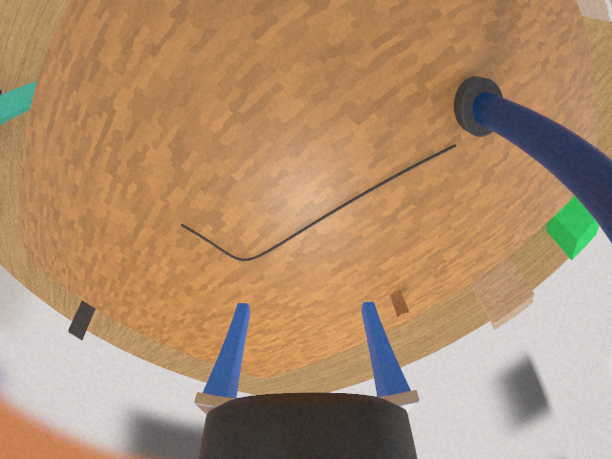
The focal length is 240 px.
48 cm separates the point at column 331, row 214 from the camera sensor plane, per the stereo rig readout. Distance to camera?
Relative to the camera, the point at column 331, row 214 sits at a depth of 48 cm.
